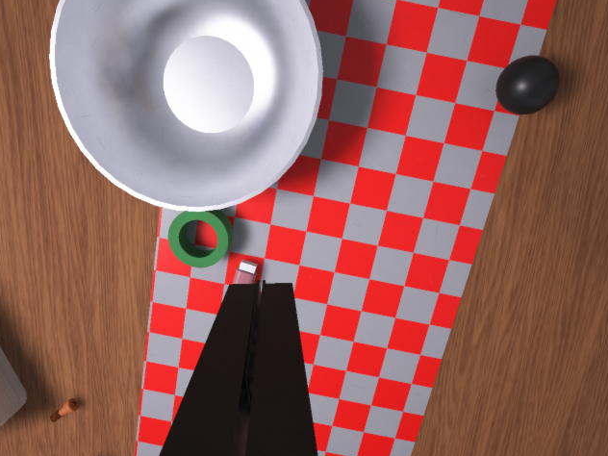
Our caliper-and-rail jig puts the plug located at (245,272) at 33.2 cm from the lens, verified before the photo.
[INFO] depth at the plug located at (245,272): 33.2 cm
